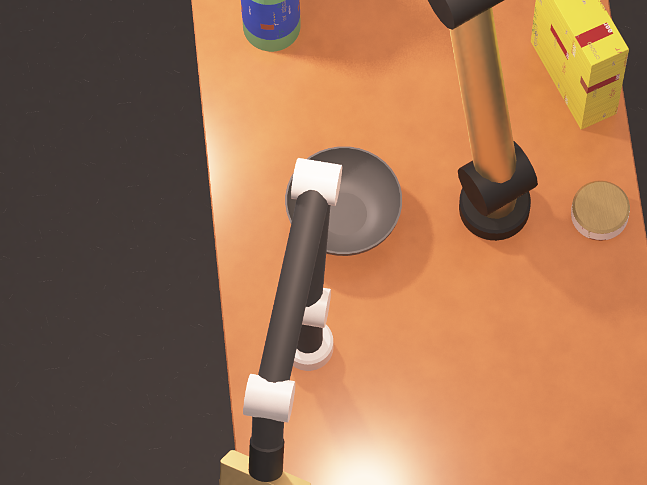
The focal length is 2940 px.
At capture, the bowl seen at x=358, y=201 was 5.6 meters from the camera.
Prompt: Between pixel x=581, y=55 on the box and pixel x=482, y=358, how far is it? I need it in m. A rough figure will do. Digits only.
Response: 0.6

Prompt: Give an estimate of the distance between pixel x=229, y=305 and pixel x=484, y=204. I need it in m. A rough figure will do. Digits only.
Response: 0.5

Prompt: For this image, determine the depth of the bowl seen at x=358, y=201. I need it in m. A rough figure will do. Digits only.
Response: 5.6

